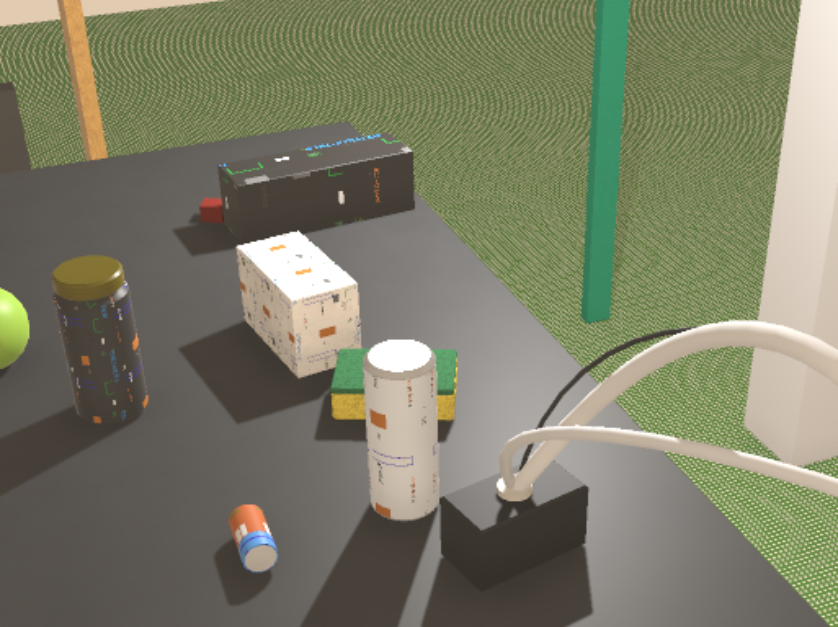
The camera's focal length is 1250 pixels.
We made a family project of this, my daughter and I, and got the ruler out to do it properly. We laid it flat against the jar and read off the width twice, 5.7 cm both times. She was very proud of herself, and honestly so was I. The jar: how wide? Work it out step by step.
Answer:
Physical size: about 5.7 cm (as stated)
There's nothing to calculate: the width is 5.7 cm.
